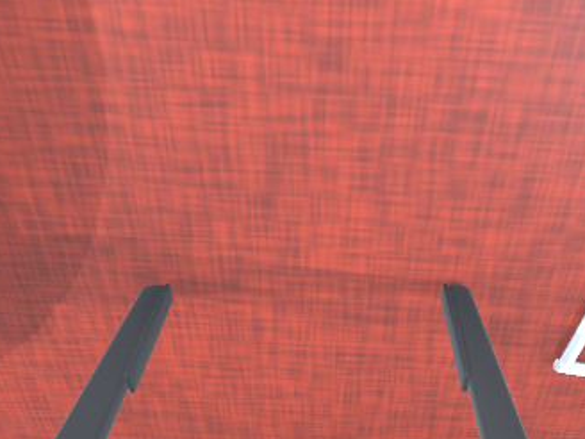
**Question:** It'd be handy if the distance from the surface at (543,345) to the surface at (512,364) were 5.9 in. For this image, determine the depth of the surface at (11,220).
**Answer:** 5.4 in.

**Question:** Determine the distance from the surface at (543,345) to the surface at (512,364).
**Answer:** 0.4 in.

